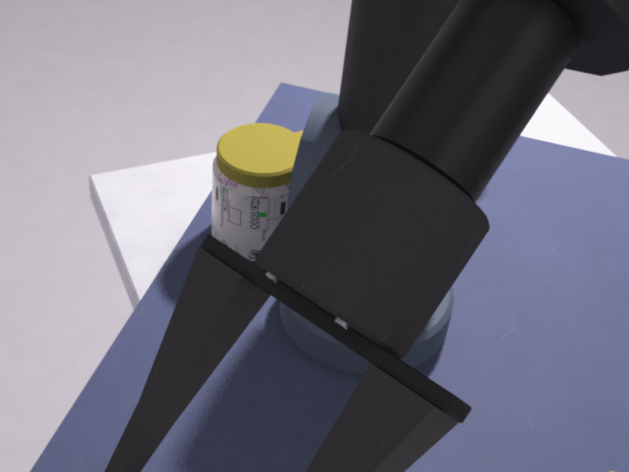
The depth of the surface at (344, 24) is 115.3 in.
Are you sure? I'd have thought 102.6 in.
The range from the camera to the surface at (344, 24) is 115.3 in.
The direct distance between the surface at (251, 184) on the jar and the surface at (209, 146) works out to 65.5 in.
